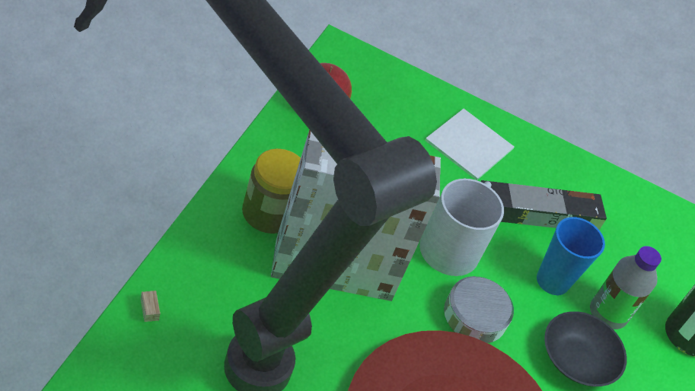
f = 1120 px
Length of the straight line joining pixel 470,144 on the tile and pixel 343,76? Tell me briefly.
A straight line from pixel 470,144 on the tile to pixel 343,76 would be 0.7 feet long.
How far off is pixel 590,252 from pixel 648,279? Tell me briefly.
The direct distance between pixel 648,279 and pixel 590,252 works out to 0.3 feet.
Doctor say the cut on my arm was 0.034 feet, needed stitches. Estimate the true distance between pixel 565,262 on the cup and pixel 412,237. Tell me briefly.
The distance from pixel 565,262 on the cup to pixel 412,237 is 0.8 feet.
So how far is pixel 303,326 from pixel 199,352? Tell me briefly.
The straight-line distance between pixel 303,326 and pixel 199,352 is 0.5 feet.
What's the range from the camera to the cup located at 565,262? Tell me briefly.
The cup located at 565,262 is at a depth of 4.7 feet.
